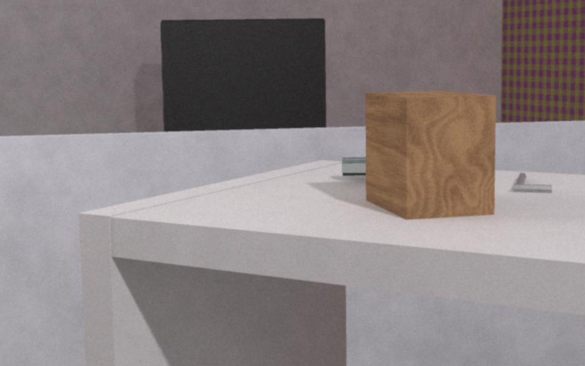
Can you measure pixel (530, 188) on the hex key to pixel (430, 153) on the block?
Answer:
9 cm
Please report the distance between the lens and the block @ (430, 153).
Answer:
39.1 cm
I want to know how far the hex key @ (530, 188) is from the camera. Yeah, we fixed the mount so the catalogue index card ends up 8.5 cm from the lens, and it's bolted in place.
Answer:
45.9 cm
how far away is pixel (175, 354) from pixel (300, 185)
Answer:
10.7 cm
